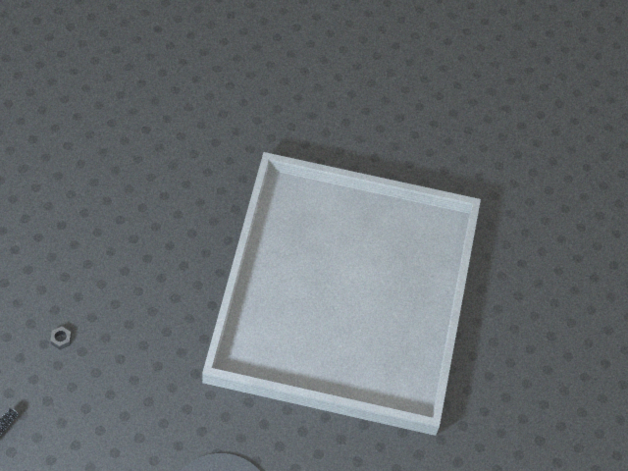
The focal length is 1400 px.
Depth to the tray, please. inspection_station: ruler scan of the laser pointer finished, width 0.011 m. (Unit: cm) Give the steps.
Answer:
Physical size ≈ 20.1 cm
Endpoints: (231, 266), (458, 317)
Size in the image = √((458 - 231)² + (317 - 266)²) = 233 px
Depth = focal length × physical size / size in the image = 1400 × 20.1 / 233 = 120.8 cm
